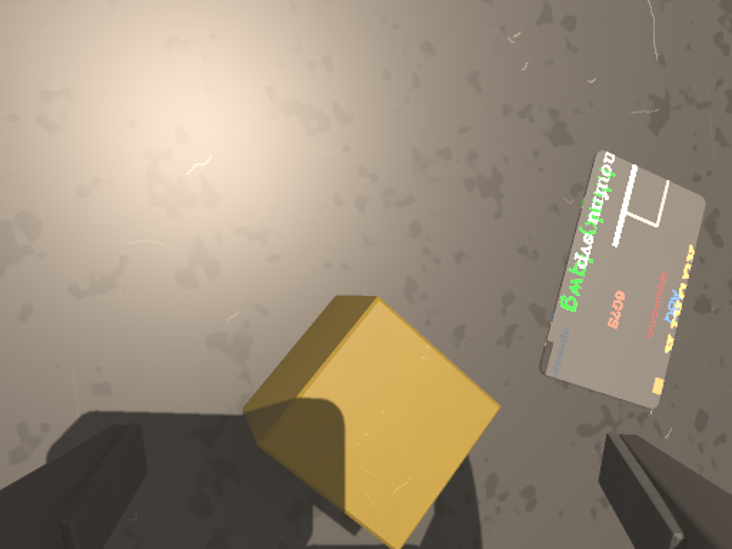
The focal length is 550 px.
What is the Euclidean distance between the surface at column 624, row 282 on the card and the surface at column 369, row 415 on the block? About 12.5 cm.
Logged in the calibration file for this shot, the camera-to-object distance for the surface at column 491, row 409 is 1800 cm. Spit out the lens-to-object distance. 1800 cm can't be right. It looks like about 14.1 cm.
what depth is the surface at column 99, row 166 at About 15.7 cm.
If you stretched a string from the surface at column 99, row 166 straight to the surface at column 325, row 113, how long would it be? About 6.9 cm.
